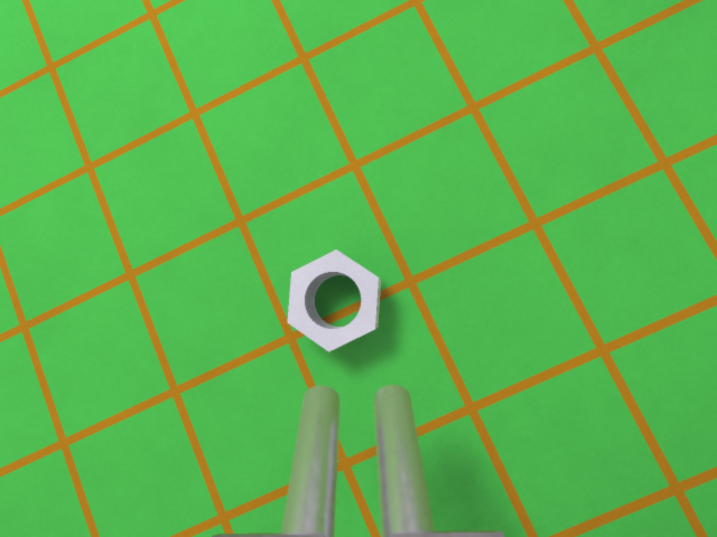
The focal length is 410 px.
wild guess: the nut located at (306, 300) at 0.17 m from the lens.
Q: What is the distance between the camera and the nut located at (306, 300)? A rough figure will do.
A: 0.15 m.
